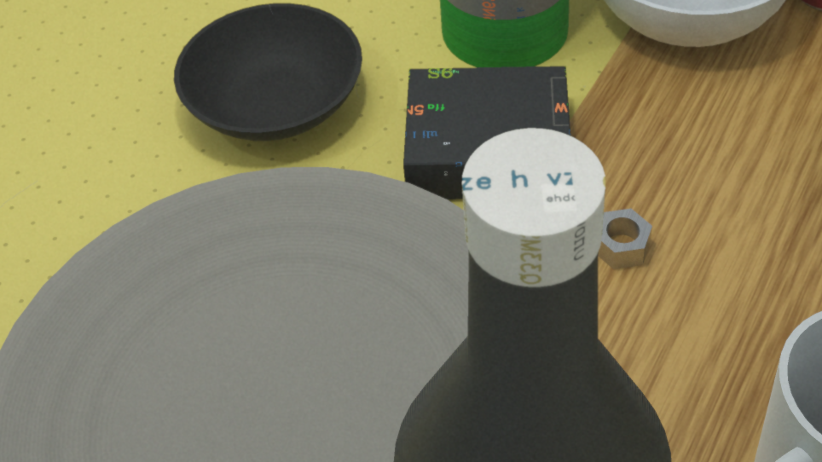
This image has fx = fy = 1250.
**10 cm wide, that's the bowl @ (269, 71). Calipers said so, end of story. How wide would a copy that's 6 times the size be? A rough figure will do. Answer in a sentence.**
Going by the figure you gave, it's 60 cm.

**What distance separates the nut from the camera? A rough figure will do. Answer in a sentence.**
Seen from the camera, the nut lies at a depth of 61 cm.

